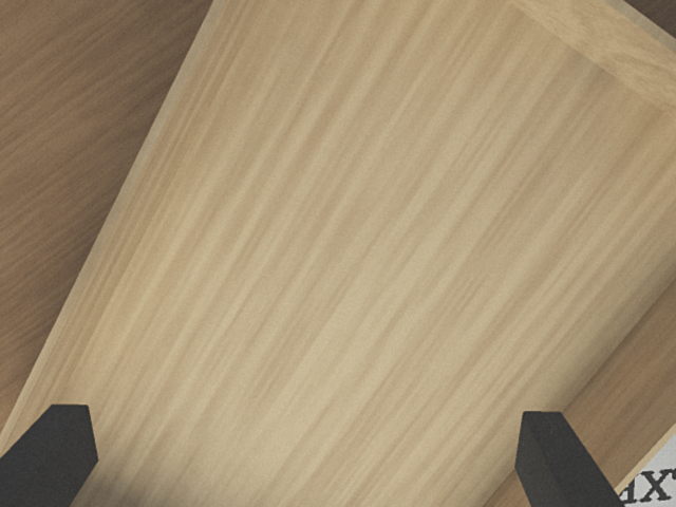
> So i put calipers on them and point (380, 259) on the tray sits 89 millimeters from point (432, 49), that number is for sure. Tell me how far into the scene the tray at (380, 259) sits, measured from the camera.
231 millimeters
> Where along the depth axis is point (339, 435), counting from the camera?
257 millimeters
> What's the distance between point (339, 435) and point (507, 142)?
159 millimeters
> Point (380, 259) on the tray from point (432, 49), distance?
89 millimeters
